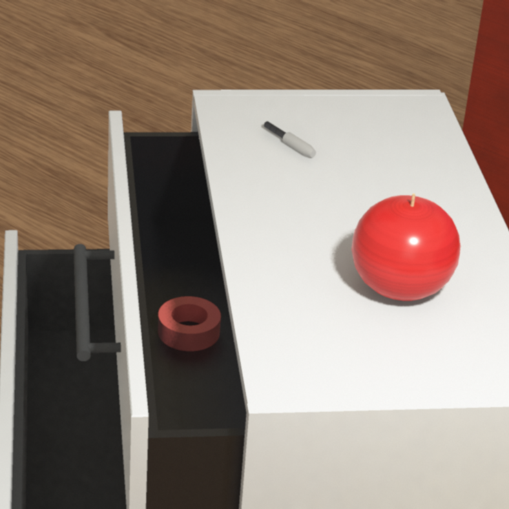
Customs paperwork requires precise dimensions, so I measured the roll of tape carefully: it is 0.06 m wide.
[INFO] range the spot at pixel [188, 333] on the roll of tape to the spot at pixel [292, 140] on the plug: 0.22 m
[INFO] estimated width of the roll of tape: 0.06 m
